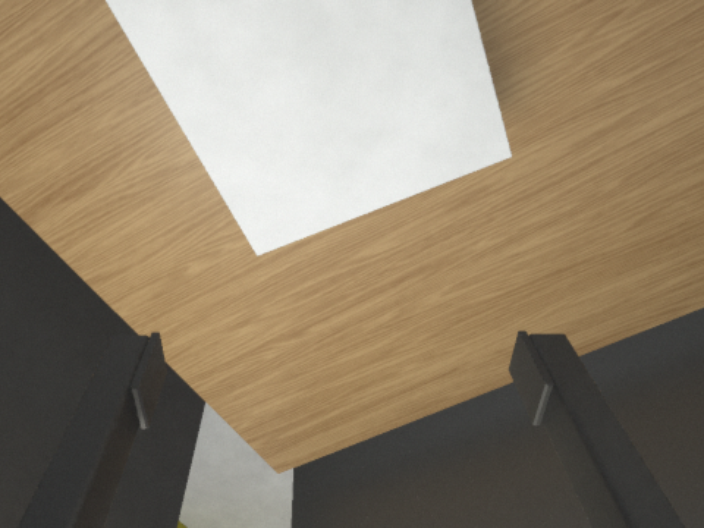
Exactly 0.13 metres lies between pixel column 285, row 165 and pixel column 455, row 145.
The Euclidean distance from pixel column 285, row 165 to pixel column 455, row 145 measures 0.13 metres.
